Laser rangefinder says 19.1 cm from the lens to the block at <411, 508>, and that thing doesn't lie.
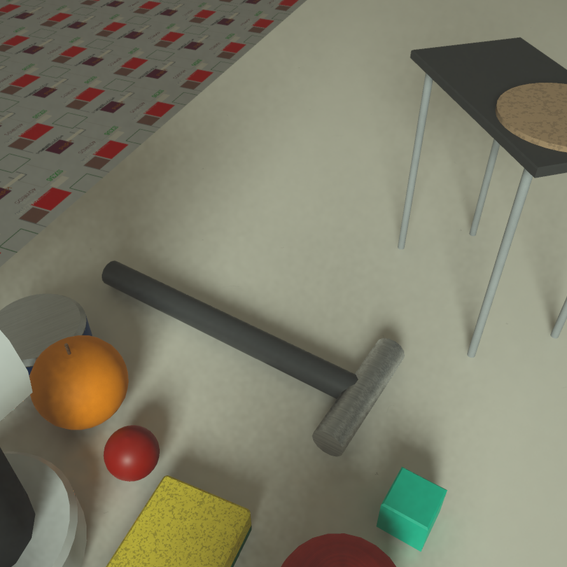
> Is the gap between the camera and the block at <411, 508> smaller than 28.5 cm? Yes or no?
yes
